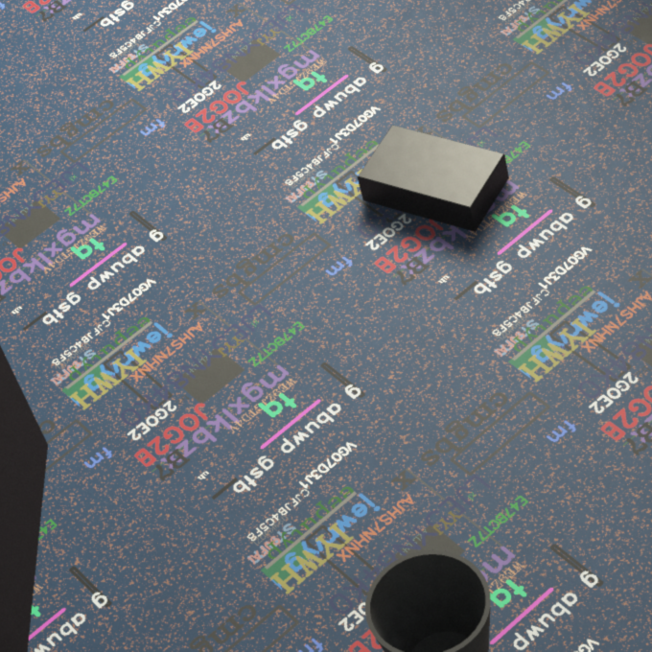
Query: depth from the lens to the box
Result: 5.2 ft.
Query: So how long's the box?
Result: 0.3 ft.
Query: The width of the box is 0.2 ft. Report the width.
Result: 0.2 ft.
